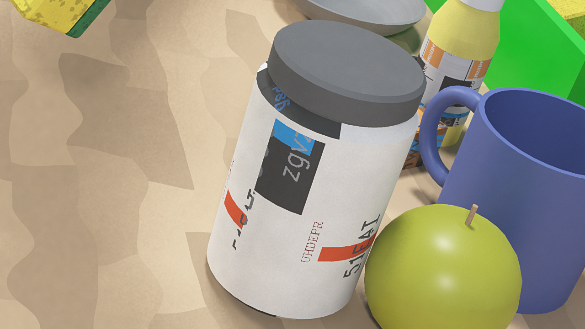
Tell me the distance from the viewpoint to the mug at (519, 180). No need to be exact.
0.49 meters
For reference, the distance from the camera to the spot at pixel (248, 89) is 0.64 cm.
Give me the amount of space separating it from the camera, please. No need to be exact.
0.64 cm can't be right. It looks like about 0.64 meters.
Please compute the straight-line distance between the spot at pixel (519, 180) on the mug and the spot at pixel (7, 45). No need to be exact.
0.31 meters
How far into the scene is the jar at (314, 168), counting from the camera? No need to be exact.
0.42 meters
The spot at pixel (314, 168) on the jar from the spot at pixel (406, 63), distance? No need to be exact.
0.06 meters
